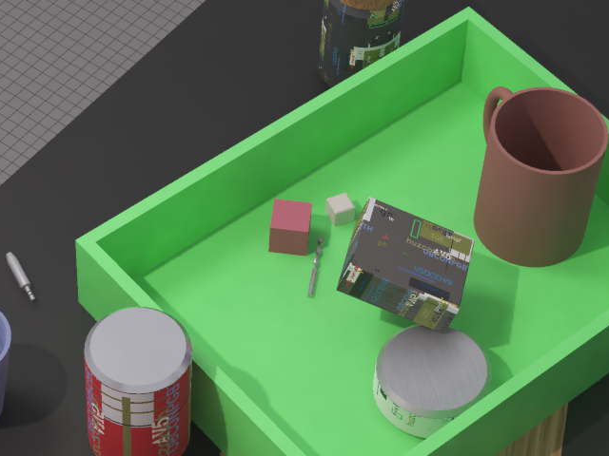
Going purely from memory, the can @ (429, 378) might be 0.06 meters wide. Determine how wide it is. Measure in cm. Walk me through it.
Distance from the camera ≈ 150.4 cm
Opposite edges: (379, 408), (474, 340)
Size in the image = √((474 - 379)² + (408 - 340)²) = 117 px
Focal length ≈ 2050 px
Actual size = distance from the camera × size in the image / focal length = 150.4 × 117 / 2050 = 8.6 cm
